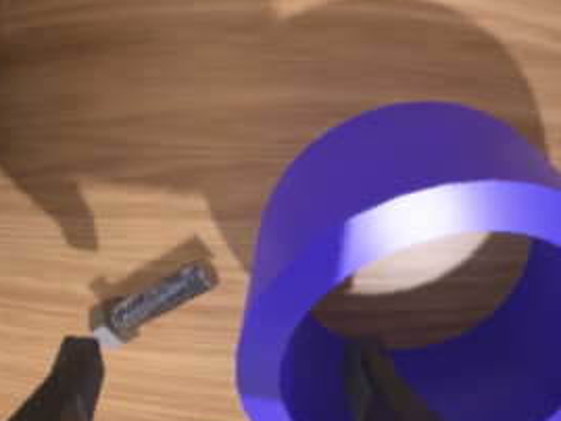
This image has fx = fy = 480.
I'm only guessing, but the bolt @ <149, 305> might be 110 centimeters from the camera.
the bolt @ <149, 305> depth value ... 13.8 centimeters
